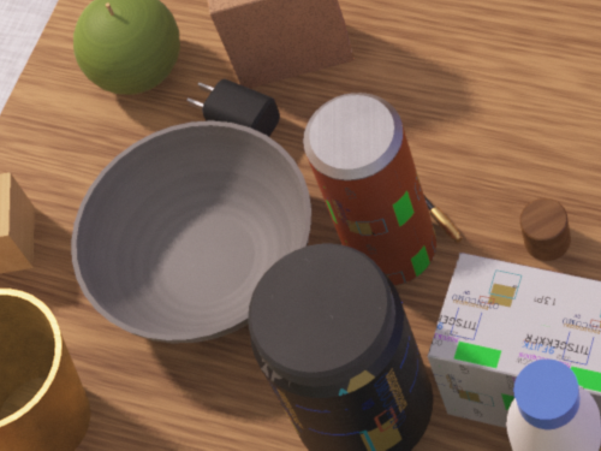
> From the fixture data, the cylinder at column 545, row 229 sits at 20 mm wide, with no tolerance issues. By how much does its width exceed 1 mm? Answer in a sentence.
That would be 19 mm.
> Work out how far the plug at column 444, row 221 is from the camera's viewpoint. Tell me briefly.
750 mm.
